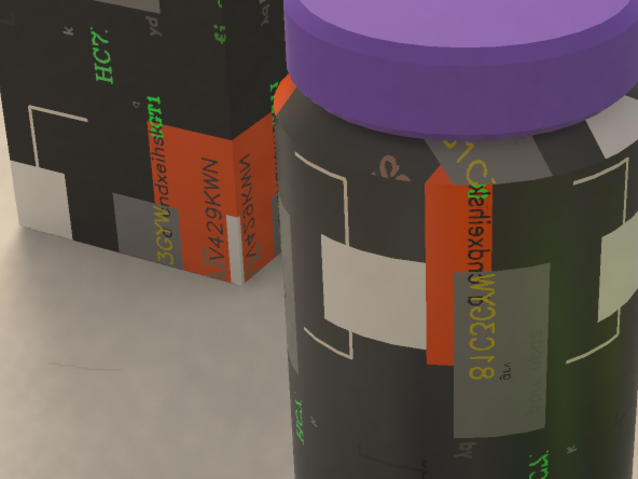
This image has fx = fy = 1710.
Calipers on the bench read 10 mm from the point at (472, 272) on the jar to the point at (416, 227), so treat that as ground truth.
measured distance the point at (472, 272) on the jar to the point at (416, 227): 10 mm
